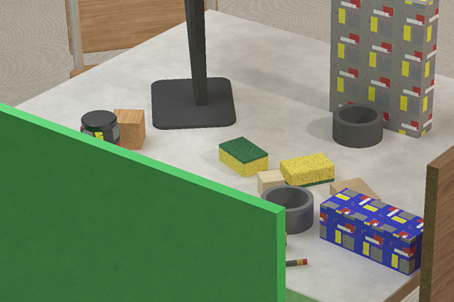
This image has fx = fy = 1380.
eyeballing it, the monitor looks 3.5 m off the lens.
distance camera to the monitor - 2.9 m
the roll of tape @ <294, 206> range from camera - 2.5 m
